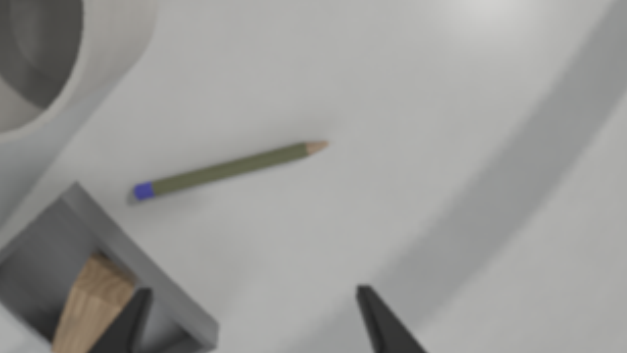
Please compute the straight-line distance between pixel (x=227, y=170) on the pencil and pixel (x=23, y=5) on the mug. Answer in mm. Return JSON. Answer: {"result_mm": 130}
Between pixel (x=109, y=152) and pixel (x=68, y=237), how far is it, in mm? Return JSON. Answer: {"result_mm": 58}
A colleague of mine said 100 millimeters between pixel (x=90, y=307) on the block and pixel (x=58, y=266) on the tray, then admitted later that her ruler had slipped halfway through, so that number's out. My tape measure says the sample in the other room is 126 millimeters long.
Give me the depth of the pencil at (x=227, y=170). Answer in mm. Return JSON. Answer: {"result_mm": 215}
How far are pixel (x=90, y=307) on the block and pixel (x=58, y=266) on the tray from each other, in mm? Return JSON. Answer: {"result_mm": 48}
